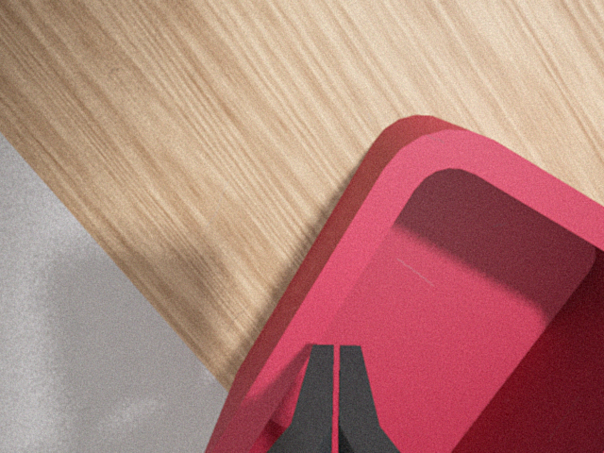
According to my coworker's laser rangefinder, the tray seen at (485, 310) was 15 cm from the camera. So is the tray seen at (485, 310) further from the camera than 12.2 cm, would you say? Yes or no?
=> Yes
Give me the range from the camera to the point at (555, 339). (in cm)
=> Around 14.3 cm
